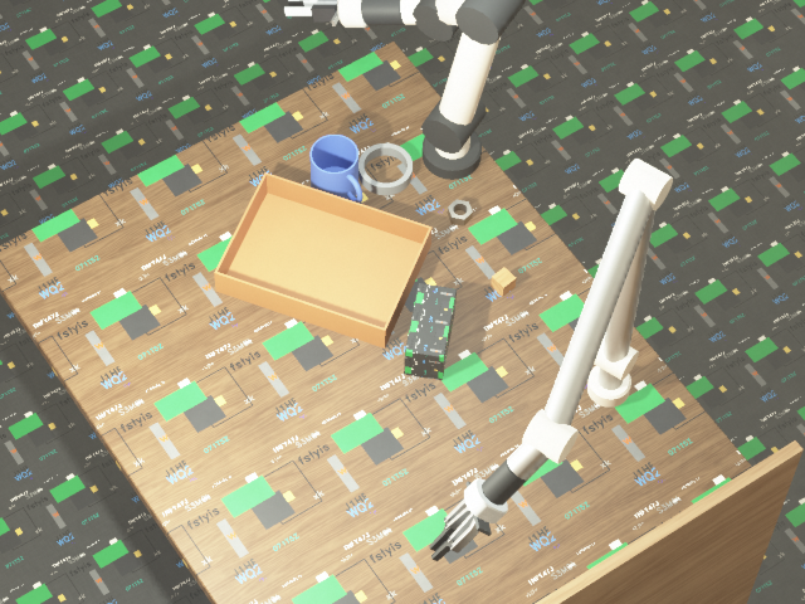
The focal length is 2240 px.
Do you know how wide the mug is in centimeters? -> 8 cm
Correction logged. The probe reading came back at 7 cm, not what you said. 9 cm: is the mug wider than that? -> no
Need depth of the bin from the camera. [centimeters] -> 338 cm
